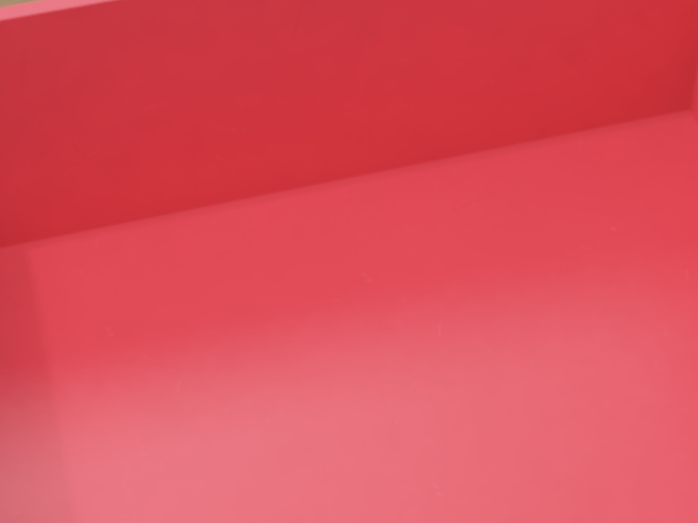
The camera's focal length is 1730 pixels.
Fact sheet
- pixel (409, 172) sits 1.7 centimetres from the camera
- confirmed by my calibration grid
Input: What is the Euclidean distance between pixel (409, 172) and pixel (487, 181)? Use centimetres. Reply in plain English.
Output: About 2 centimetres apart.
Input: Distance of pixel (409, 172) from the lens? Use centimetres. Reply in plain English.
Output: About 48 centimetres, going by the photo. Is 1.7 centimetres a typo?
